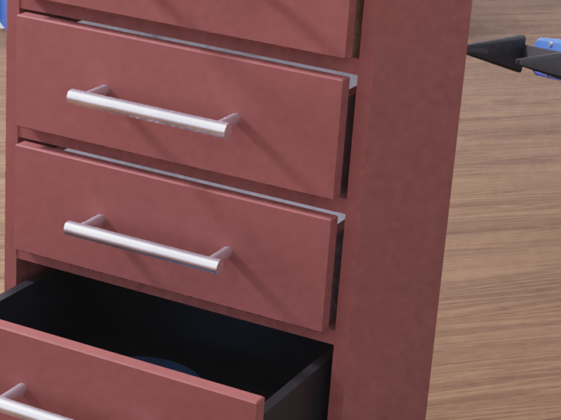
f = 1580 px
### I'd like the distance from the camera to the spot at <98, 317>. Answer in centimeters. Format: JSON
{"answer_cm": 135.7}

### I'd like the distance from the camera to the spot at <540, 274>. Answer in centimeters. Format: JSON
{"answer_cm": 187}

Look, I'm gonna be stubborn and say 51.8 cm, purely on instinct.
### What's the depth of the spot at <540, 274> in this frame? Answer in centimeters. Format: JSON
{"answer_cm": 187}

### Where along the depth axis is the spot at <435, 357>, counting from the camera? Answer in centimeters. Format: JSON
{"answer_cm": 163.2}

